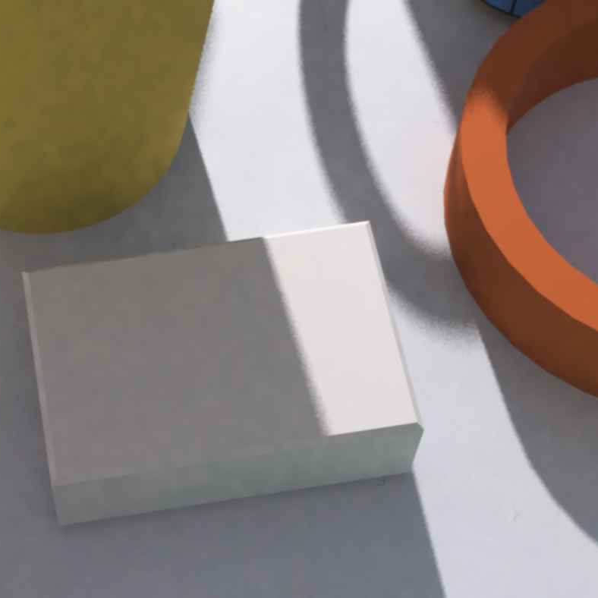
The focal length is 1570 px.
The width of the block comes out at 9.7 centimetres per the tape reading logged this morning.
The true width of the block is 9.7 centimetres.
